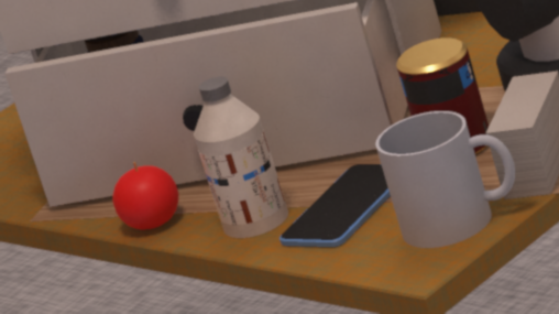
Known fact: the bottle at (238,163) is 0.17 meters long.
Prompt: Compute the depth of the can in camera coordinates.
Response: approximately 3.36 meters

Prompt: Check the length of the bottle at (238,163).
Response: 0.17 meters

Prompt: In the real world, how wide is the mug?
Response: approximately 0.13 meters

